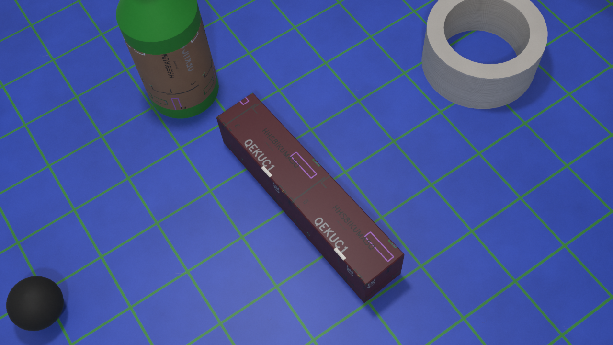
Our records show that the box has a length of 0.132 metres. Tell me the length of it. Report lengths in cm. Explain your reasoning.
Actual size ≈ 13.2 cm (your figure)
No estimate is needed, so the answer is 13.2 cm.
